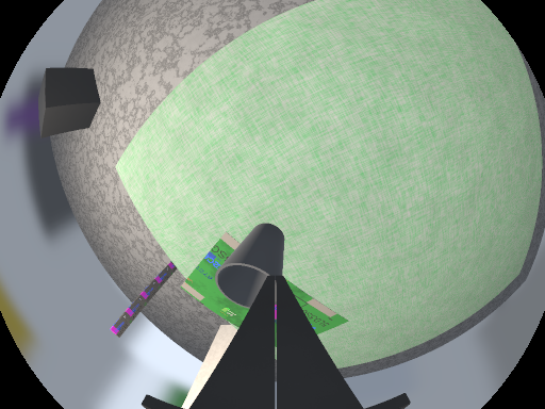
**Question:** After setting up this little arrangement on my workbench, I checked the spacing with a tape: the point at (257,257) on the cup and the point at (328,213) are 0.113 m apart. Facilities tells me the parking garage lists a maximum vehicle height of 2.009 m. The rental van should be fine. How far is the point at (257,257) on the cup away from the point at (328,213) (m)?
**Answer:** 0.113 m

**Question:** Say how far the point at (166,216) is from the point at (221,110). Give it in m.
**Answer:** 0.208 m

